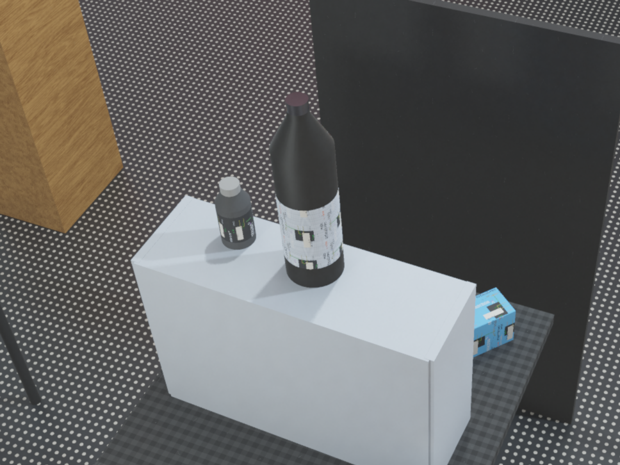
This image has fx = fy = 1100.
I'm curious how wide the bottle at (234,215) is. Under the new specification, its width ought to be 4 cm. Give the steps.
Distance ≈ 163.2 cm
Edges: (217, 216), (252, 210)
Span in pixels = √((252 - 217)² + (216 - 210)²) = 36 px
Actual span = distance × span in pixels / focal length = 163.2 × 36 / 1100 = 5.3 cm
